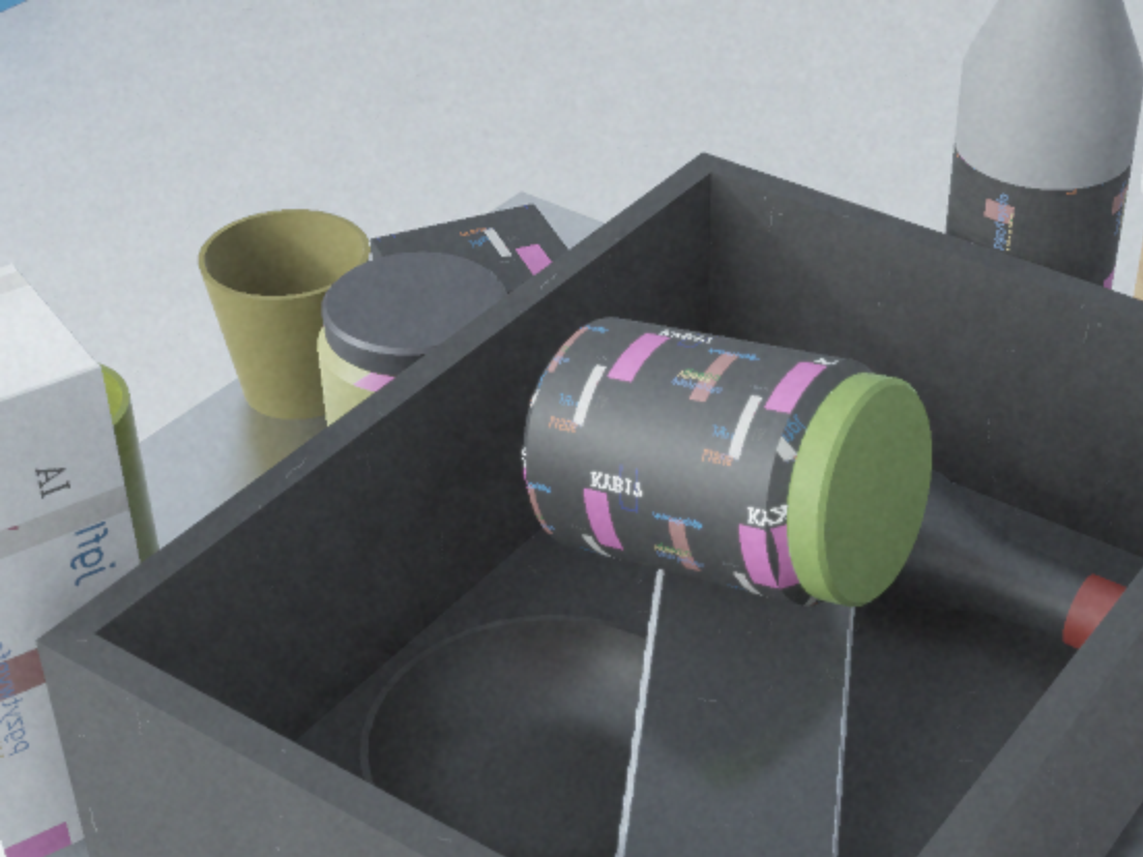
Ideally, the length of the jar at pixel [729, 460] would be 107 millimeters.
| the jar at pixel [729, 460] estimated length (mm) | 148 |
